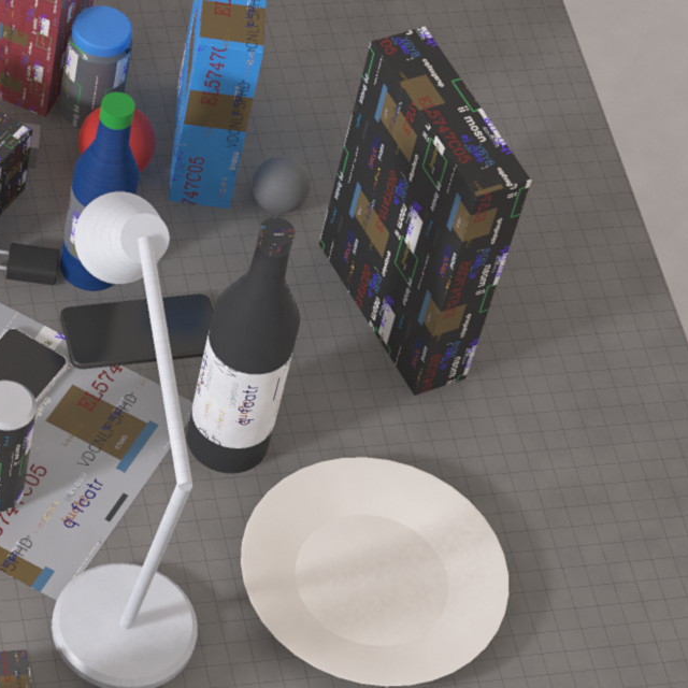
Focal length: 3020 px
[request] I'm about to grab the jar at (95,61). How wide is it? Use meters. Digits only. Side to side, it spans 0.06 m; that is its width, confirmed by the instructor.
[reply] 0.06
